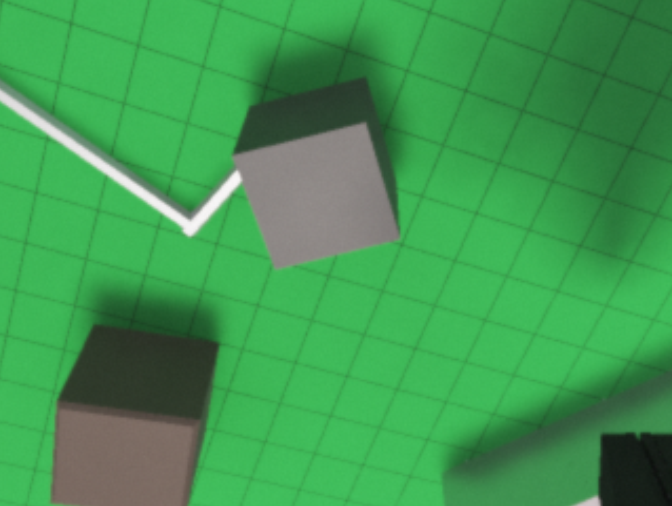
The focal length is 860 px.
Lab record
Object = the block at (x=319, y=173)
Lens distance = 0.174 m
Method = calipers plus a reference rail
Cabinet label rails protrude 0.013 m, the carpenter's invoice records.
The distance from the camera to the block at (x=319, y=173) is 0.174 m.
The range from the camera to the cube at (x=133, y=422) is 0.203 m.
